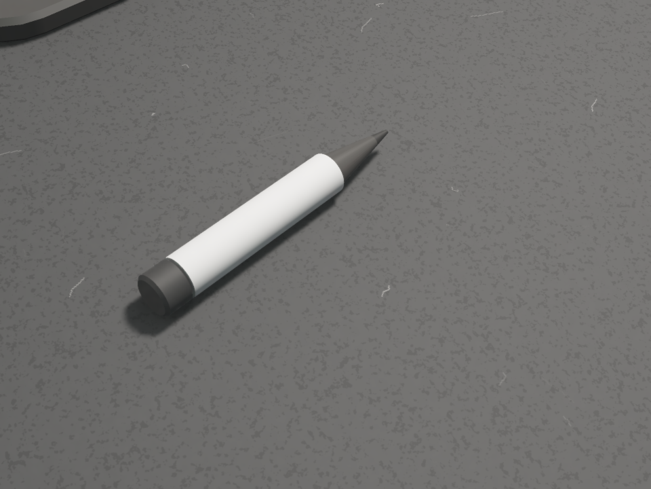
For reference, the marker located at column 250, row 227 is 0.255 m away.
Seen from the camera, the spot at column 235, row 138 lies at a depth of 0.295 m.
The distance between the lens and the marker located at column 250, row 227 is 0.255 m.
